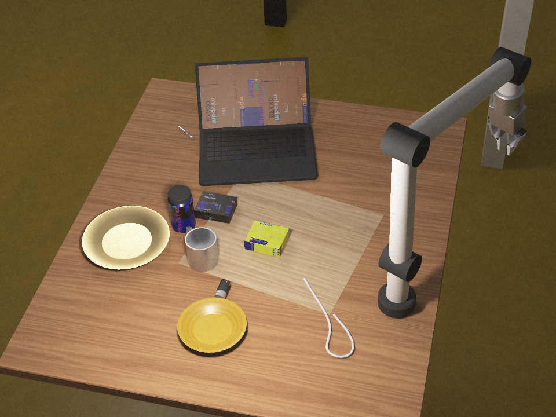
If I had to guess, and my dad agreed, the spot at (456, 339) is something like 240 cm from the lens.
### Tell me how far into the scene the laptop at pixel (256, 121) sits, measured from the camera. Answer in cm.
262 cm

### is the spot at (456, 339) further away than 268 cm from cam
yes

